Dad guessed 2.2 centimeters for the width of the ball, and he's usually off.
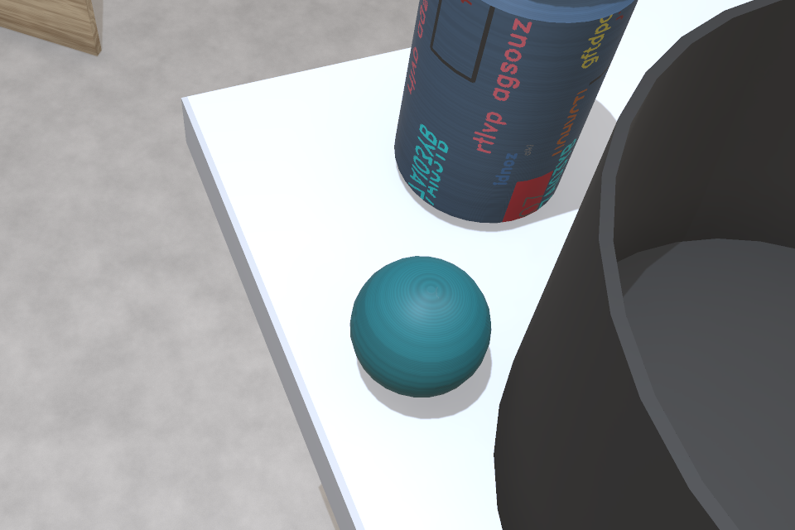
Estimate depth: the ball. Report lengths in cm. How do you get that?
Real size ≈ 4.1 cm
Edges: (350, 326), (490, 326)
Size in the image = 490 − 350 = 140 px
Focal length ≈ 890 px
Depth = focal length × real size / size in the image = 890 × 4.1 / 140 = 26.1 cm
